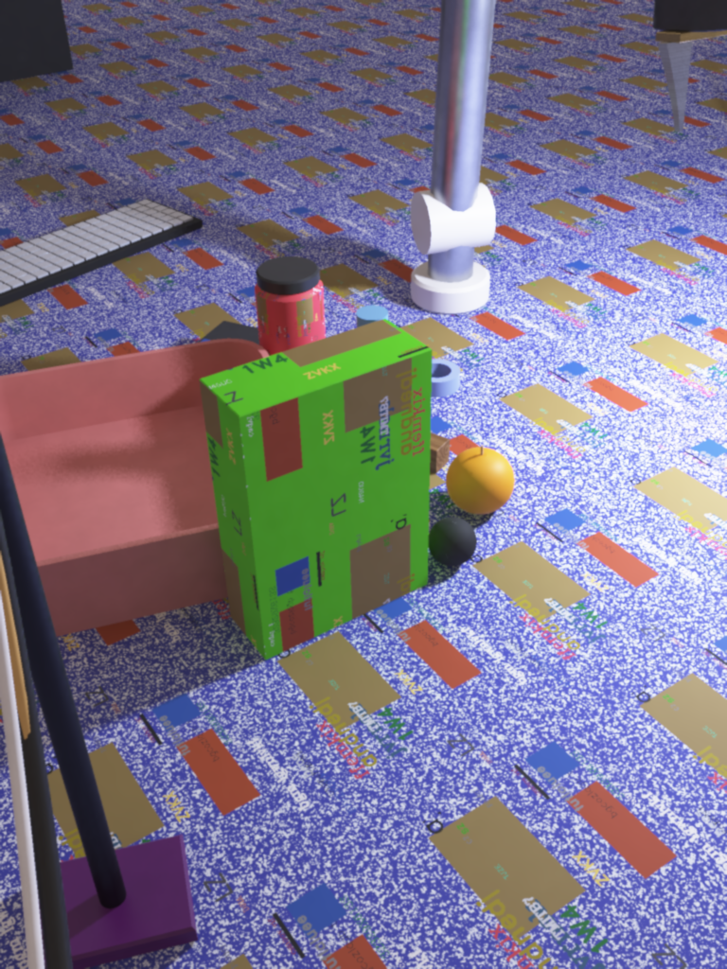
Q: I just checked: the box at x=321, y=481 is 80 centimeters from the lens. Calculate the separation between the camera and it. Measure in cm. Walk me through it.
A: Distance from the camera: about 80.0 cm (as stated)
Answer: 80.0 cm
